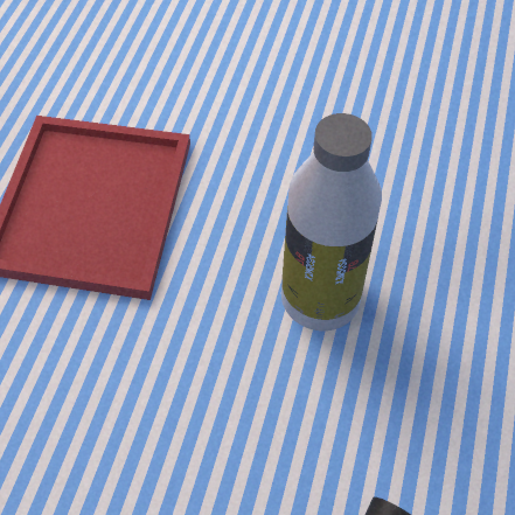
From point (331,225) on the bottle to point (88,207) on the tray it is 8.6 inches.
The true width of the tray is 4.9 inches.
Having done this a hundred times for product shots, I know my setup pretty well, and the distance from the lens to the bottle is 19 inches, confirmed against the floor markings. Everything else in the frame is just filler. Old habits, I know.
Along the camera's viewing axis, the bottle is 19 inches out.
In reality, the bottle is 1.9 inches wide.
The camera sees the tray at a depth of 25 inches.
